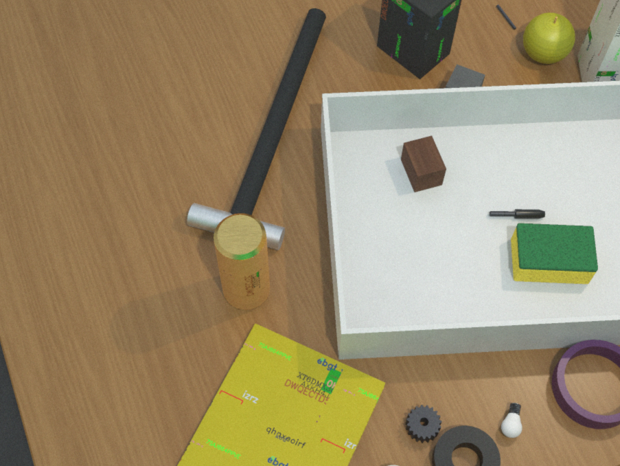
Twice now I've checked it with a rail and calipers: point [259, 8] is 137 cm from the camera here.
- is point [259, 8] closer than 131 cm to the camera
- no
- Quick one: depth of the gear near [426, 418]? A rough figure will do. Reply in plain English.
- Depth: 107 cm.
